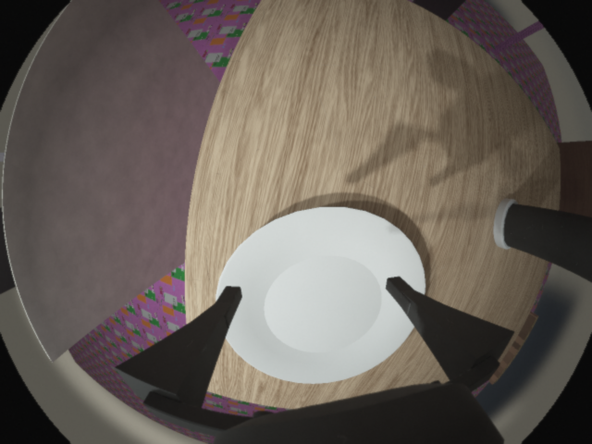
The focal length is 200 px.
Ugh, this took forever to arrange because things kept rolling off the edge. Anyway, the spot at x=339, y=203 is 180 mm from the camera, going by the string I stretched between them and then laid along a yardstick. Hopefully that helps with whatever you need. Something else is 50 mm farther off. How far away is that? 230 mm.
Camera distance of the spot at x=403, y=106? 164 mm.
